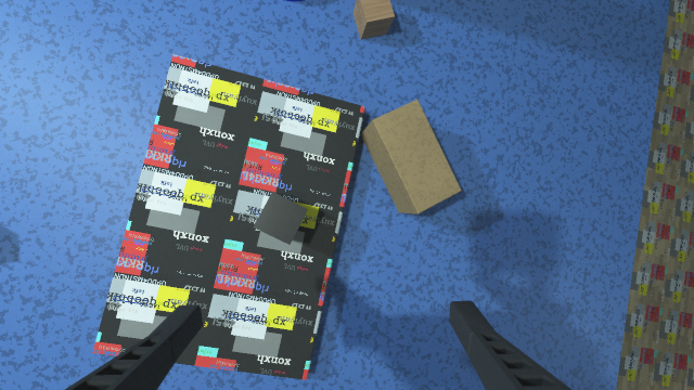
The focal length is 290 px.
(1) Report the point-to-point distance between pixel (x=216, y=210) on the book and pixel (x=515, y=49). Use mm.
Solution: 346mm
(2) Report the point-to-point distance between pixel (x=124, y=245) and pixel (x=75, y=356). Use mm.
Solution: 103mm
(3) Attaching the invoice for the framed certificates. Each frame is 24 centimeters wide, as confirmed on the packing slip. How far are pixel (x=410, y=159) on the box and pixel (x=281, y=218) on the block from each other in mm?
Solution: 113mm
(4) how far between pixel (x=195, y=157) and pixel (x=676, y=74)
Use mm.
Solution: 2050mm
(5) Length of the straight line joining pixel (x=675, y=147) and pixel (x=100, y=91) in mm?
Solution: 2021mm
